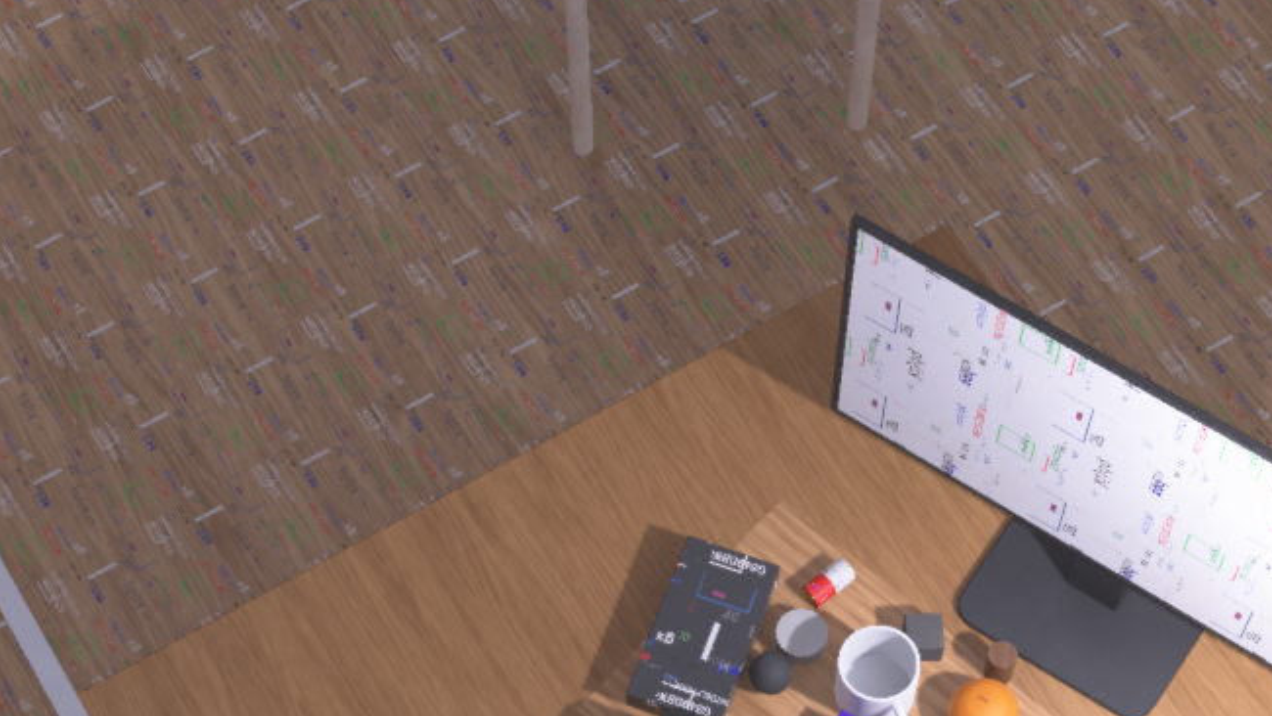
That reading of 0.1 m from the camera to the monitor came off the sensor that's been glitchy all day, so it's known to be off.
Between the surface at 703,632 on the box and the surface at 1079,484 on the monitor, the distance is 0.41 m.
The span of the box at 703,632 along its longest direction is 0.17 m.
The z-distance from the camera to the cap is 2.98 m.
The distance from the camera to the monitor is 2.79 m.
